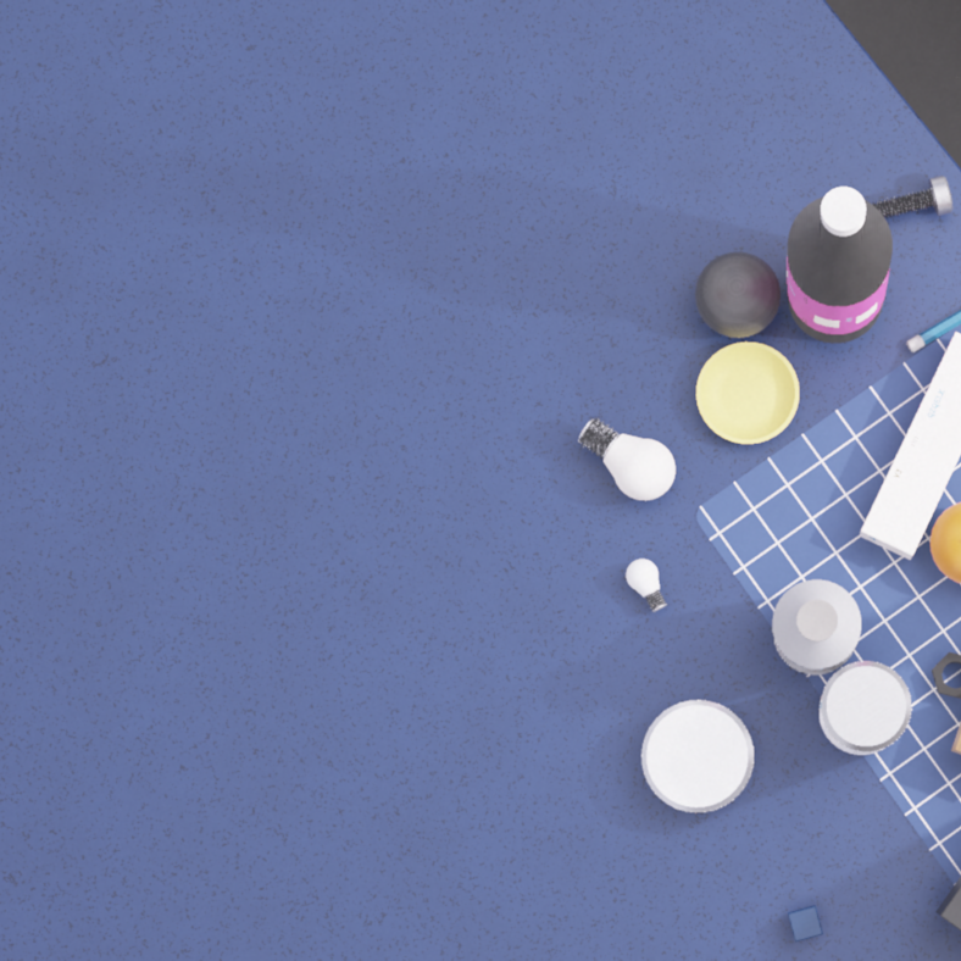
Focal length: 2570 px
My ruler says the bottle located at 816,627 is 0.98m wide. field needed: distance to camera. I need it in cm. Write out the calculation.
0.98m can't be right, so I'll go by the picture.
Actual size ~ 6.4 cm
Endpoints: (773, 627), (860, 627)
Size in the image = 860 - 773 = 87 px
Distance from the camera = focal length * actual size / size in the image = 2570 * 6.4 / 87 = 189.1 cm
